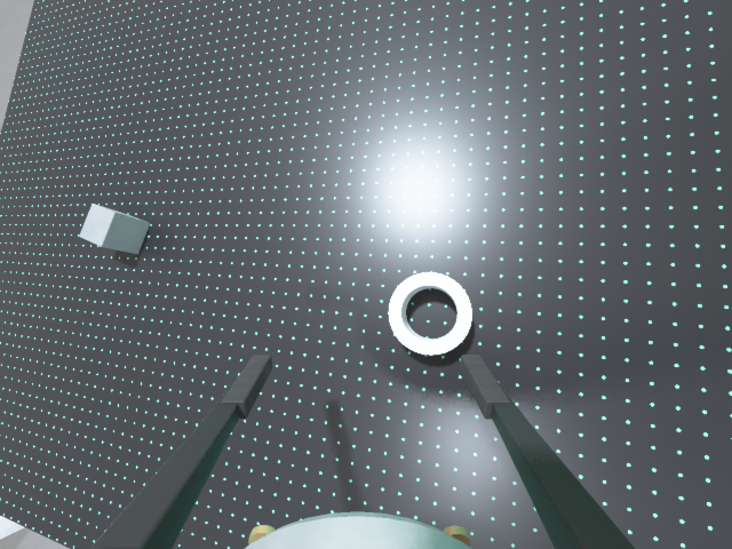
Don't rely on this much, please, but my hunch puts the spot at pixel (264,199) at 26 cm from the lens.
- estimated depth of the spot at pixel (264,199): 24 cm
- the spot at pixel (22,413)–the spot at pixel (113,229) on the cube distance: 21 cm
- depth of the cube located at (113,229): 25 cm
